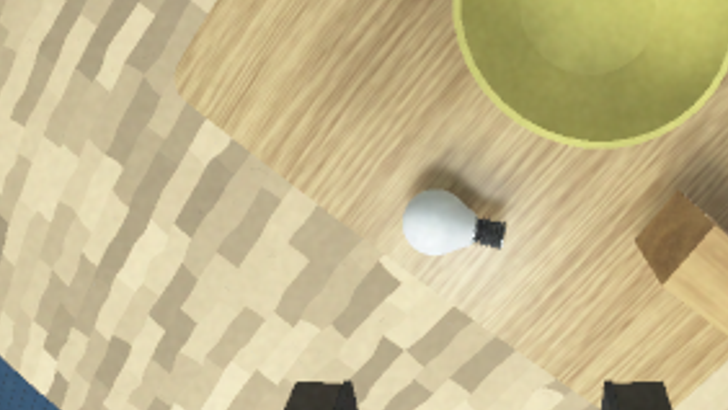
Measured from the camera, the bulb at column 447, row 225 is 24.8 cm away.
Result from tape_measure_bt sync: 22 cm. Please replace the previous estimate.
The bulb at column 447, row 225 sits 22 cm from the camera.
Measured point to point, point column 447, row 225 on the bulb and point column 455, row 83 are 5.7 cm apart.
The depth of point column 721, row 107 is 20.6 cm.
